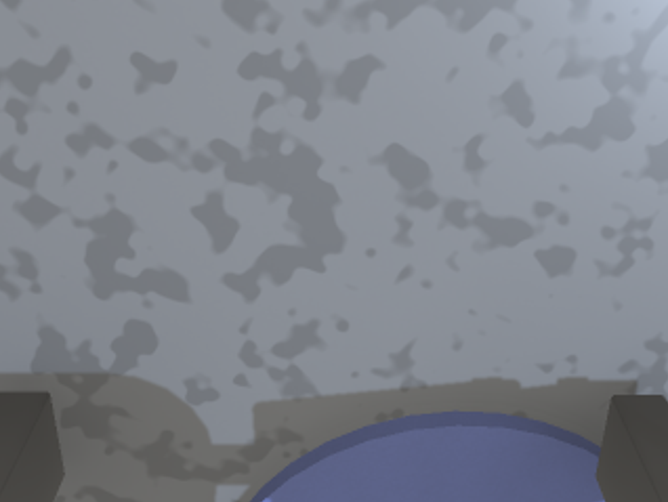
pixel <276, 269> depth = 133 mm
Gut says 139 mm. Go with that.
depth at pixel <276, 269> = 133 mm
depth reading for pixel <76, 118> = 120 mm
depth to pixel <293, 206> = 128 mm
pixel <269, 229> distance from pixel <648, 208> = 62 mm
